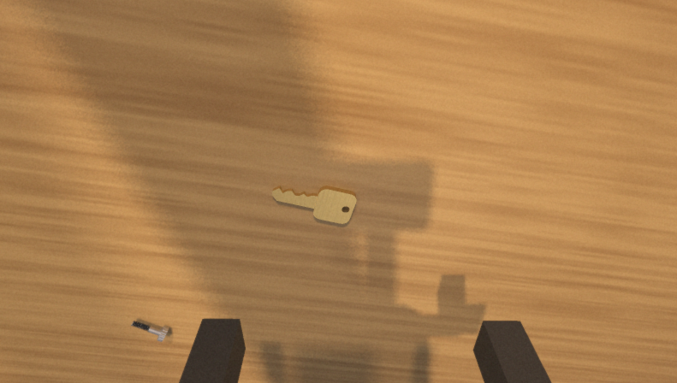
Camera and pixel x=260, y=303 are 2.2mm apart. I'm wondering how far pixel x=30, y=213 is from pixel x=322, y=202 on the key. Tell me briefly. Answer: Looks like 154mm.
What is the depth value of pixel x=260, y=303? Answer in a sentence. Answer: 2.2mm can't be right. It looks like about 234mm.
